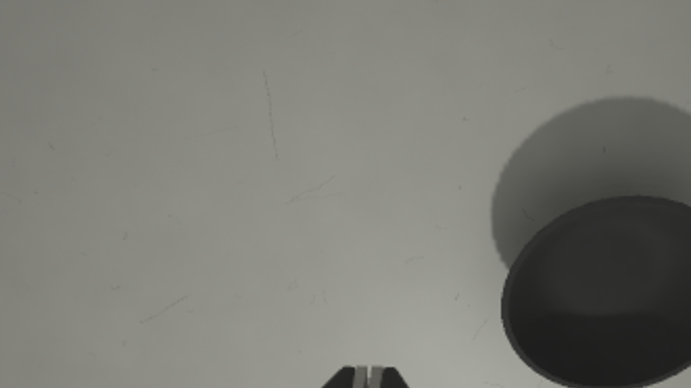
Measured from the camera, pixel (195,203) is 25.5cm away.
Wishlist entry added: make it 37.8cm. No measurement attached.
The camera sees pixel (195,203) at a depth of 25.5cm.
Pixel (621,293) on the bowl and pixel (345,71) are 15.7cm apart.
